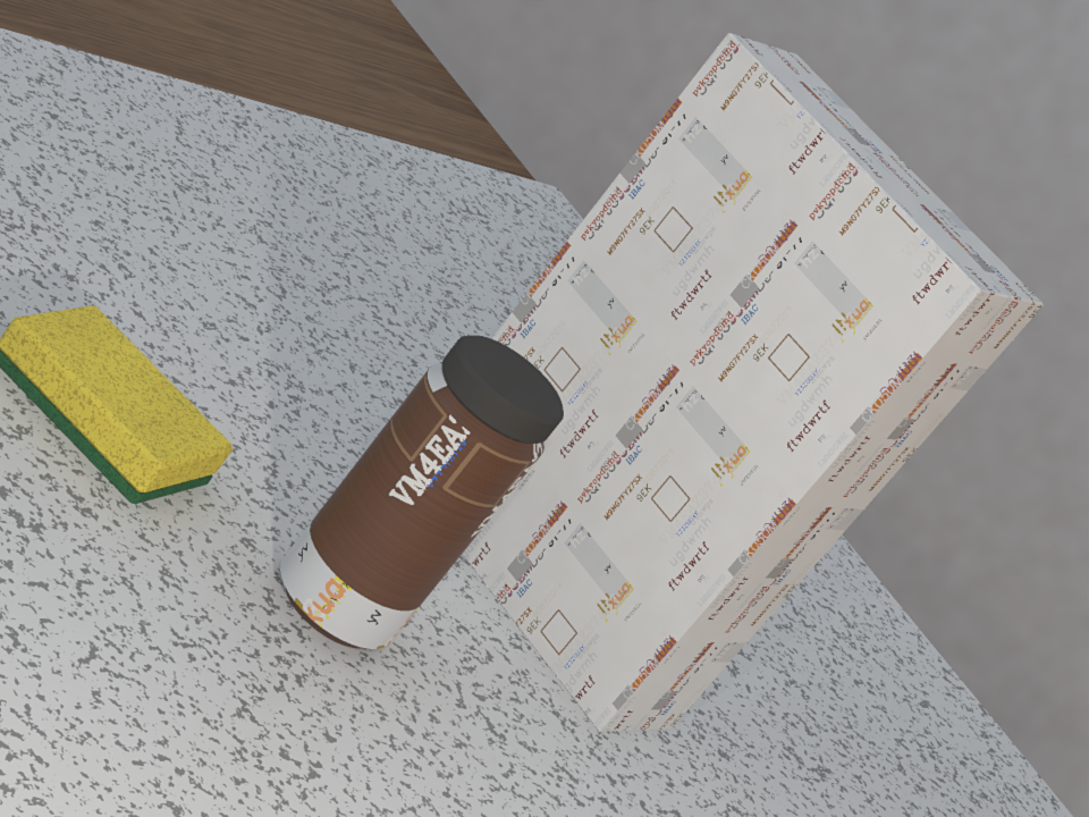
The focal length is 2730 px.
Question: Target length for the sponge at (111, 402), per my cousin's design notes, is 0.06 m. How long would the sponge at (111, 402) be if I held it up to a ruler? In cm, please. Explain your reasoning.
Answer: Distance from the camera ~ 122.1 cm
Edge pixels: (26, 316), (194, 487)
Apparent size = sqrt((194 - 26)**2 + (487 - 316)**2) = 240 px
Actual size = distance from the camera * apparent size / focal length = 122.1 * 240 / 2730 = 10.7 cm
